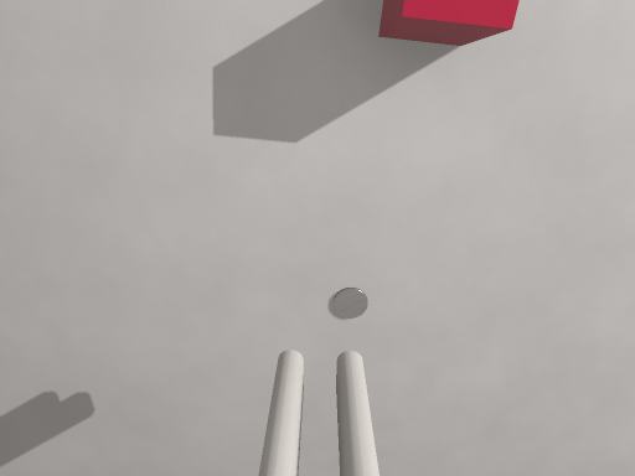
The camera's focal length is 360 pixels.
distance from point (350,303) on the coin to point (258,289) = 5.6 centimeters
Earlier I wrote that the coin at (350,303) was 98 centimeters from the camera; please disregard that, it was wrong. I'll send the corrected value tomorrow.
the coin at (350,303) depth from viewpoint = 21.9 centimeters
